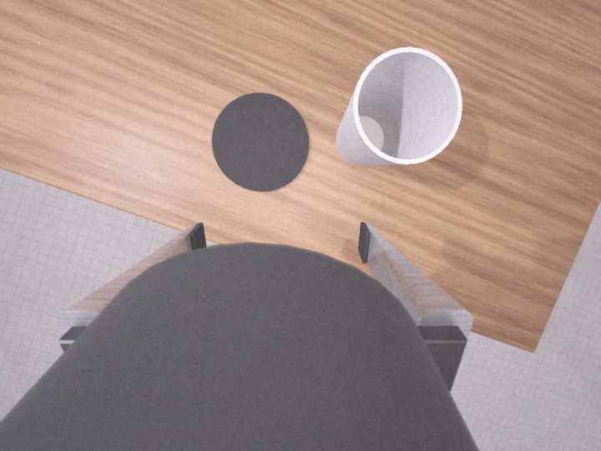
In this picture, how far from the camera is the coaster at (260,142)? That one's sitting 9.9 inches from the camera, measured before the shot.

9.9 inches.

